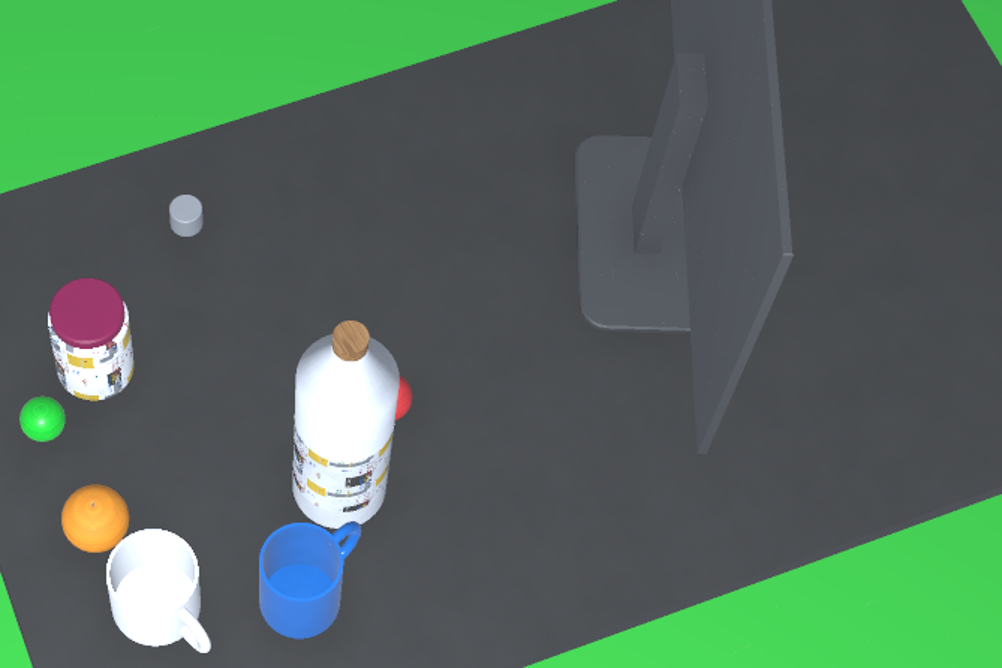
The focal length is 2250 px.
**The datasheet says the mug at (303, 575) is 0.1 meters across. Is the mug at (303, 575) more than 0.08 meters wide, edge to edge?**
Yes

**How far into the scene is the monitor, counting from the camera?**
2.63 meters

